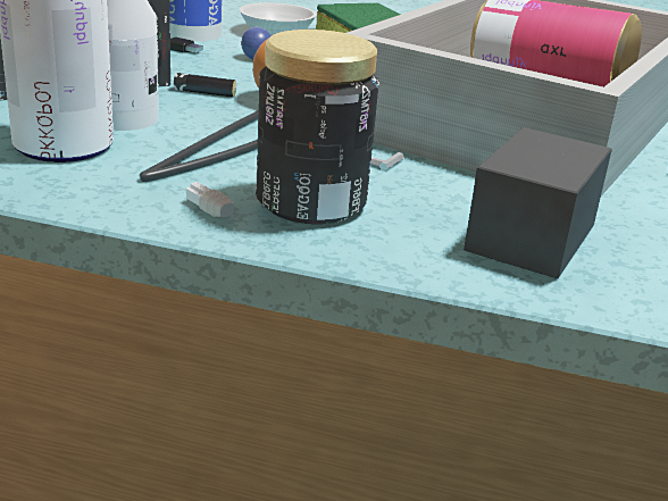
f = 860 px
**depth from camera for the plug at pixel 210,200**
approximately 50.8 cm

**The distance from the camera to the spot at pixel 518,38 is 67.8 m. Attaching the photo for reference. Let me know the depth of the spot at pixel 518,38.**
Roughly 67.8 cm. The 67.8 m figure must have the wrong number or unit.

